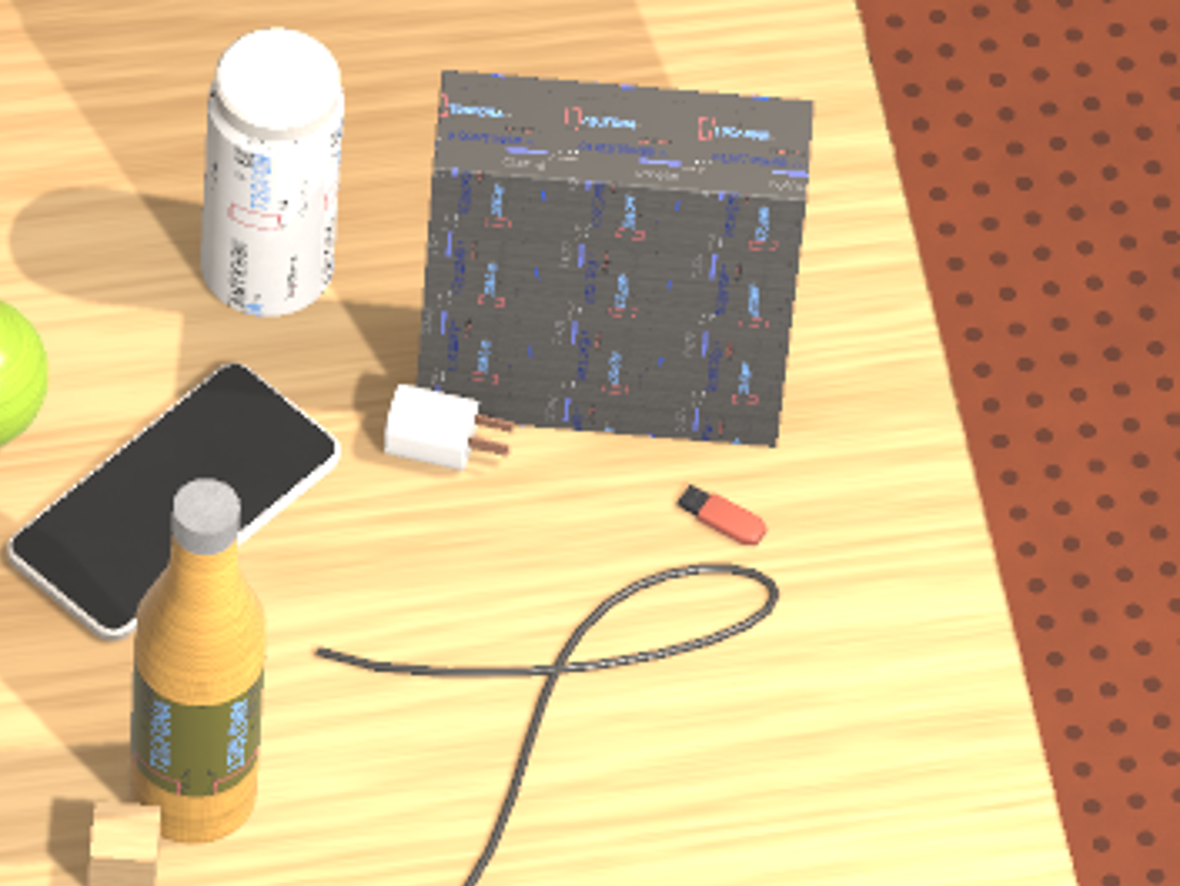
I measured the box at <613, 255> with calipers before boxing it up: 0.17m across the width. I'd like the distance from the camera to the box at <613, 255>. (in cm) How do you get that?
Actual span = 17.0 cm (from the question)
Endpoints: (429, 243), (796, 274)
Span in the image = sqrt((796 - 429)^2 + (274 - 243)^2) = 368 px
Focal length: about 11550 px
Distance = focal length * actual span / span in the image = 11550 * 17.0 / 368 = 533.6 cm
